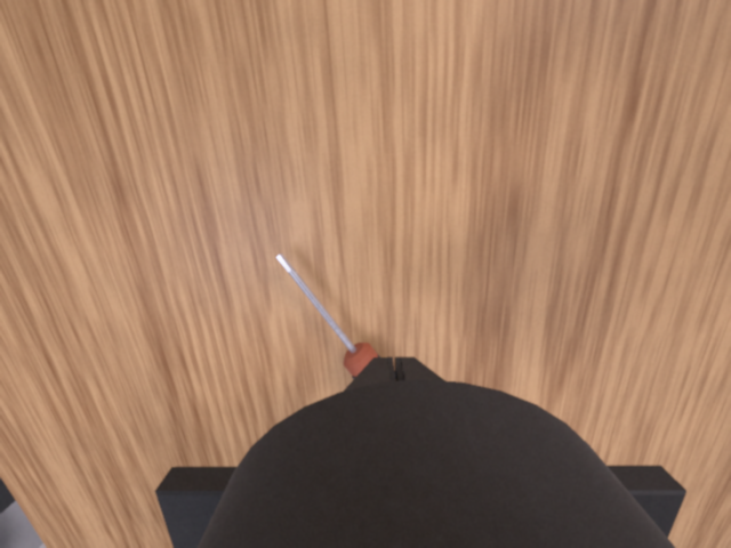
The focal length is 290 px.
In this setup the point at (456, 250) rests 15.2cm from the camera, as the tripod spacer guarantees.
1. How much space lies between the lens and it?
15.2cm.
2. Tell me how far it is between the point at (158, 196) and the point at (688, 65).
25.1cm.
